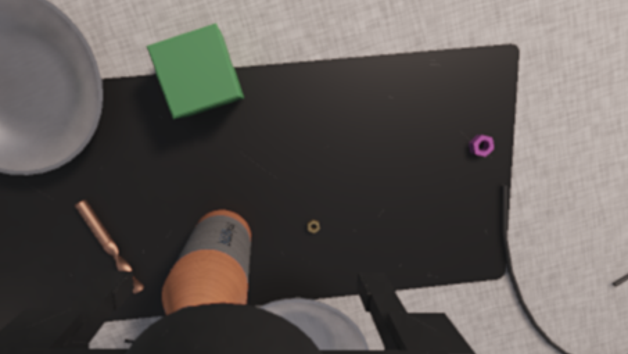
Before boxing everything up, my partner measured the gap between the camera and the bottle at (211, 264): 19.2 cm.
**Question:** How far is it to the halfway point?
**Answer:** 9.6 cm

